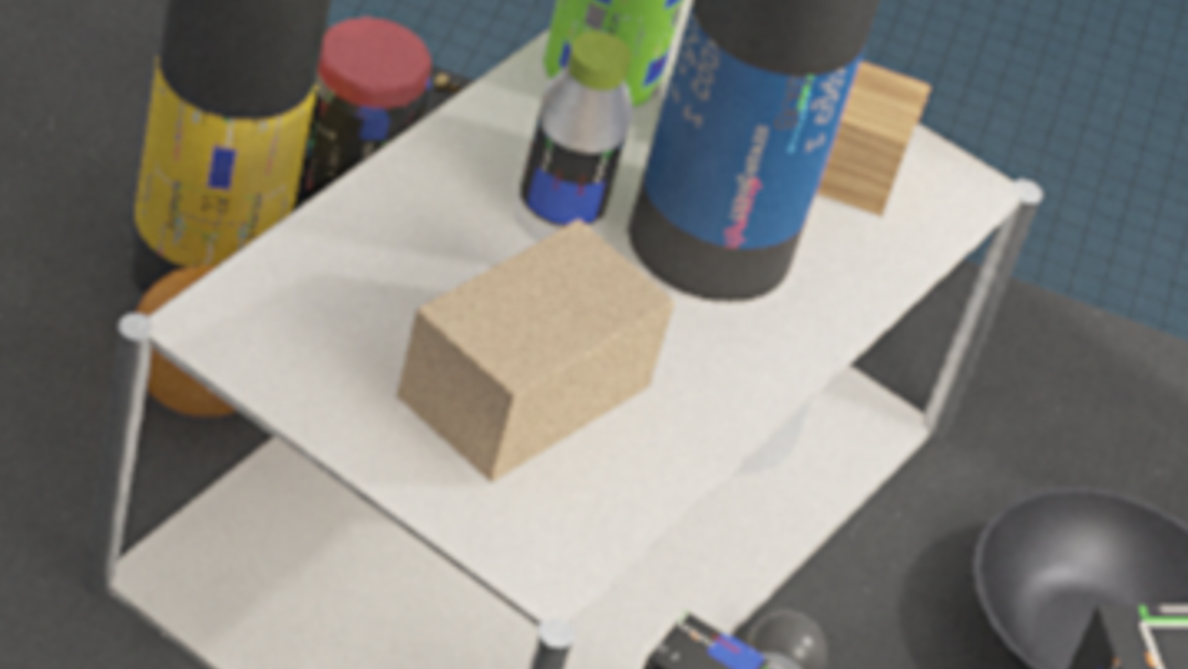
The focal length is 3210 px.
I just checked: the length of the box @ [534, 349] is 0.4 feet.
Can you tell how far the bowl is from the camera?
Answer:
5.6 feet.
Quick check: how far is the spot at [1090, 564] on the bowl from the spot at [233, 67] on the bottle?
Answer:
1.7 feet.
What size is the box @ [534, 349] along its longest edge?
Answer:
0.4 feet.
